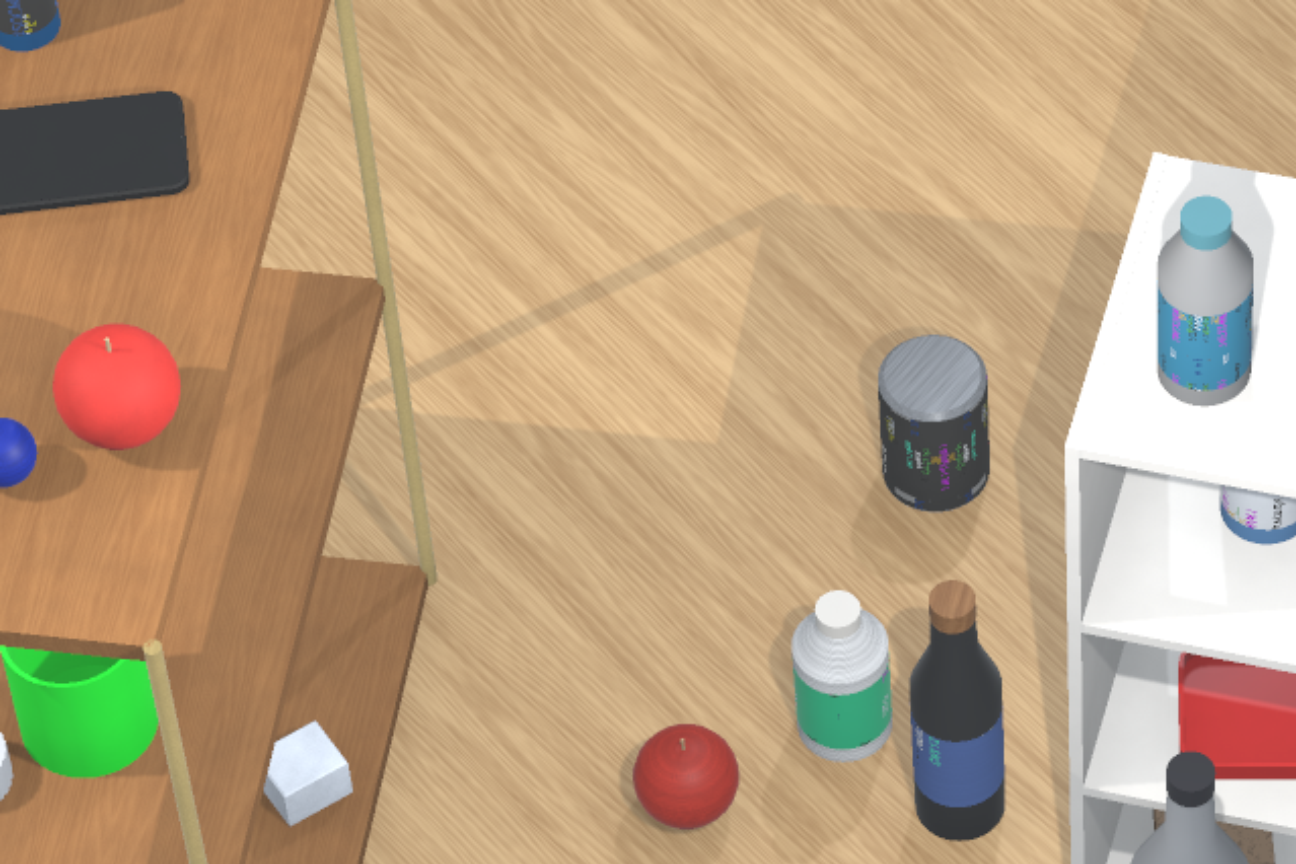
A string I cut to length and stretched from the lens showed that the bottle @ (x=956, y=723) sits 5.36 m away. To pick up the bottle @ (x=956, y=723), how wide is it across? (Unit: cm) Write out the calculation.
Distance ≈ 536.0 cm (your figure)
Endpoints: (910, 712), (1001, 708)
Size in pixels = sqrt((1001 - 910)^2 + (712 - 708)^2) = 91 px
Focal length ≈ 6480 px
Real size = distance * size in pixels / focal length = 536.0 * 91 / 6480 = 7.5 cm
